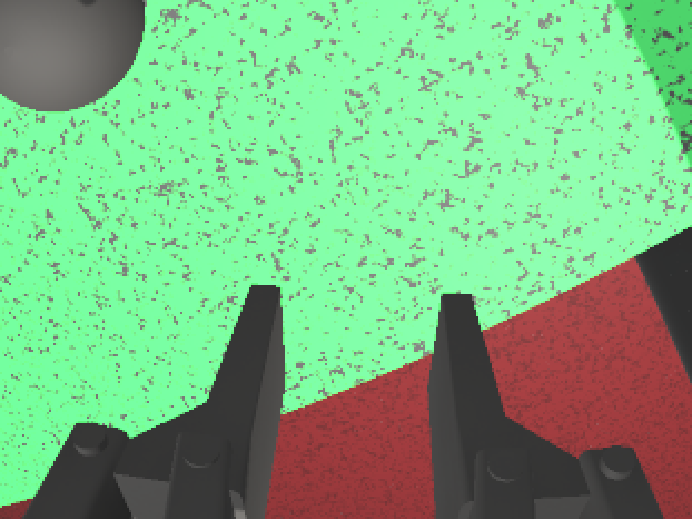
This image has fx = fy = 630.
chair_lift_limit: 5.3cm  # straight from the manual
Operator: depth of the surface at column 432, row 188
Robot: 22.8cm
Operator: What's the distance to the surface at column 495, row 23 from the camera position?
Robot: 18.9cm
